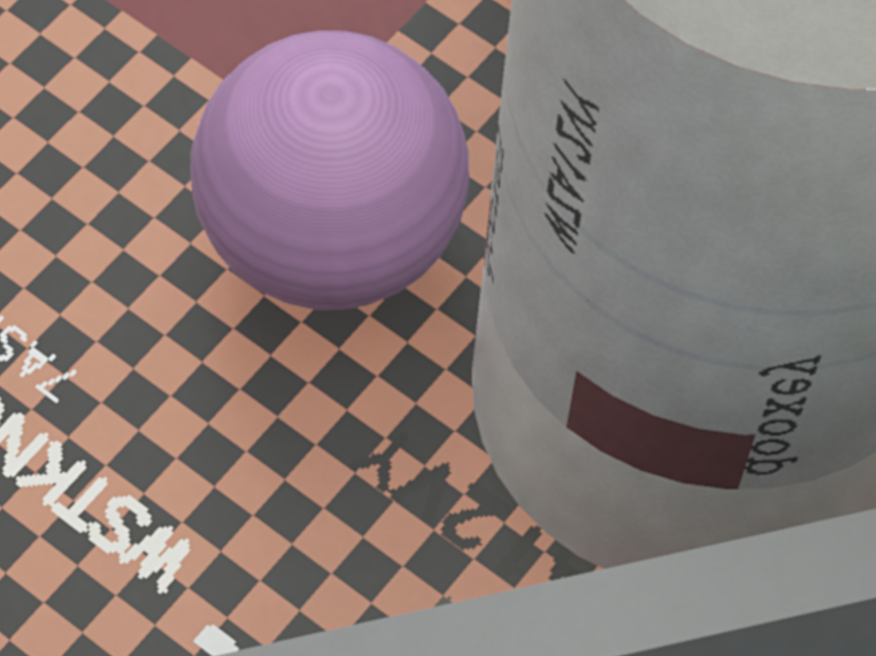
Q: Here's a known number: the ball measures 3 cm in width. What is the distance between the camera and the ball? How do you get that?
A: Real size ≈ 3.0 cm (your figure)
Edges: (191, 170), (468, 170)
Size in the image = 468 - 191 = 277 px
Focal length ≈ 2720 px
Distance = focal length * real size / size in the image = 2720 * 3.0 / 277 = 29.5 cm
